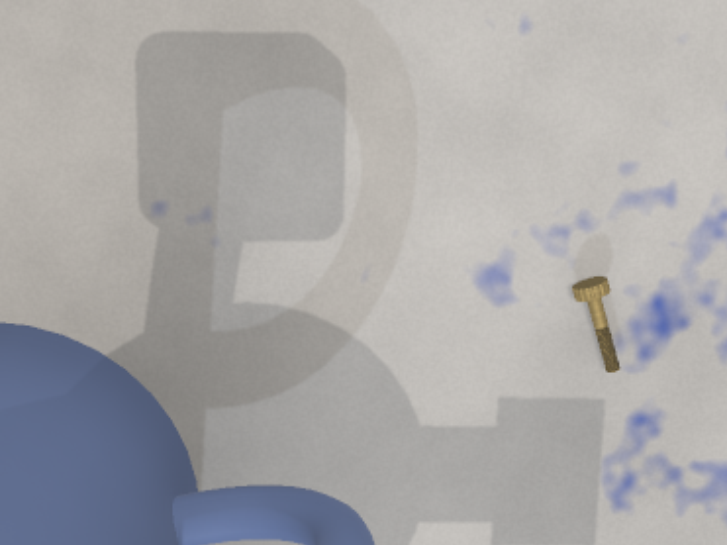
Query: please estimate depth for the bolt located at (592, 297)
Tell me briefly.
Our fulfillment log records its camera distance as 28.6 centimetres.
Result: It's 28.6 centimetres away.
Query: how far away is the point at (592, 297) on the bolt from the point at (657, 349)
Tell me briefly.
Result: Straight line: 2.9 centimetres.
